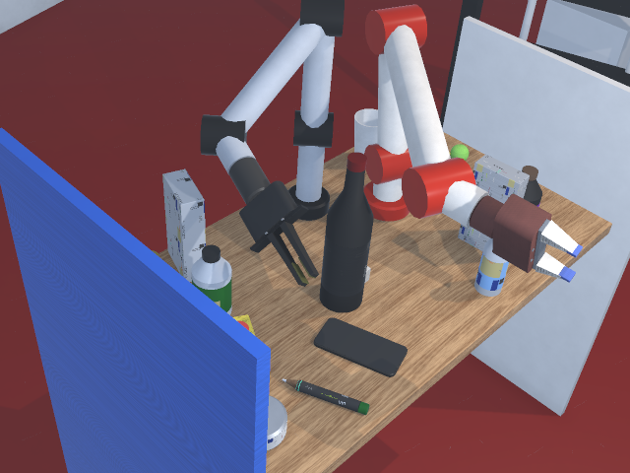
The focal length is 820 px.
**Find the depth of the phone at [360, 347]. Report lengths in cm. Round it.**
135 centimeters

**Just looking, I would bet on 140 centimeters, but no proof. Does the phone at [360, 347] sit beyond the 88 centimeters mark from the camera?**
Yes

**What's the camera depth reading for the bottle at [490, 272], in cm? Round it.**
143 centimeters

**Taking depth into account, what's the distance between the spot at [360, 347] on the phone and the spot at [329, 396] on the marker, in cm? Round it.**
12 centimeters

